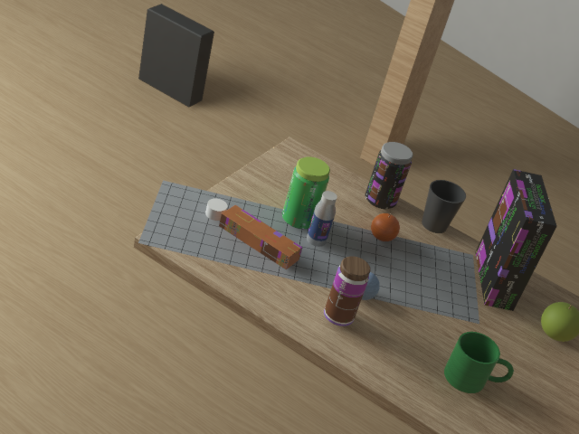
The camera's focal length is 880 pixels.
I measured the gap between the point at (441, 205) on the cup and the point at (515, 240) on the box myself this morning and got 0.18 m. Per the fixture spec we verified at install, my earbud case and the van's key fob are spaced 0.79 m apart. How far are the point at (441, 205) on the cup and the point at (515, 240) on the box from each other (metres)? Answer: 0.18
